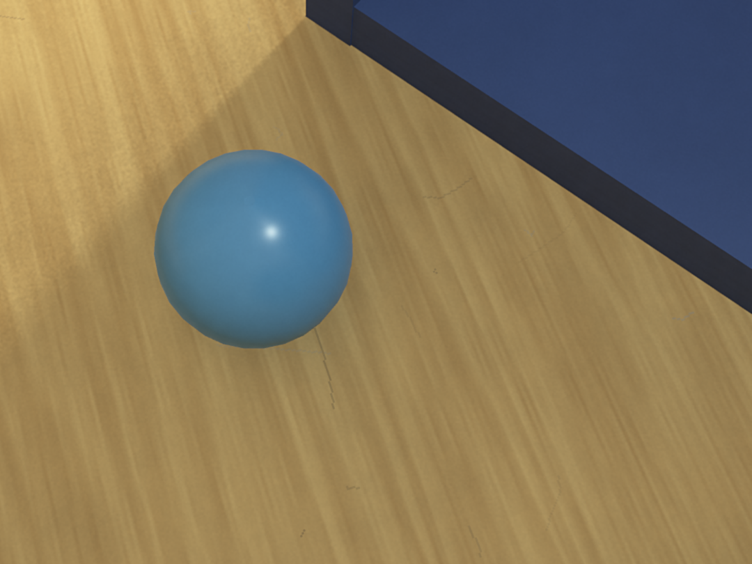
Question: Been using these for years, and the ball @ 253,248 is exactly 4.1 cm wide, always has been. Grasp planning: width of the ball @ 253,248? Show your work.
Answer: Physical size ≈ 4.1 cm (as stated)
Answer: 4.1 cm
